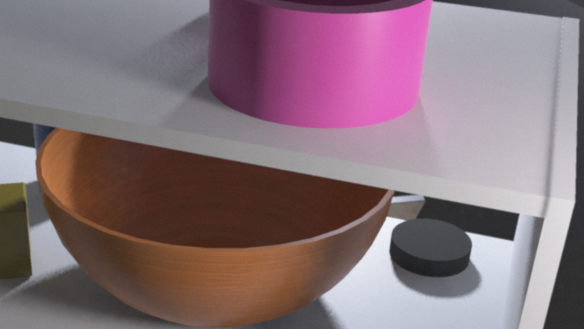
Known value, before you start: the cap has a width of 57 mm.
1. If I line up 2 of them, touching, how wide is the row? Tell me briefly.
That would be 114 mm.
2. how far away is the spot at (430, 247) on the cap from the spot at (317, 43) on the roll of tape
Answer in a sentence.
The straight-line distance between the spot at (317, 43) on the roll of tape and the spot at (430, 247) on the cap is 278 mm.
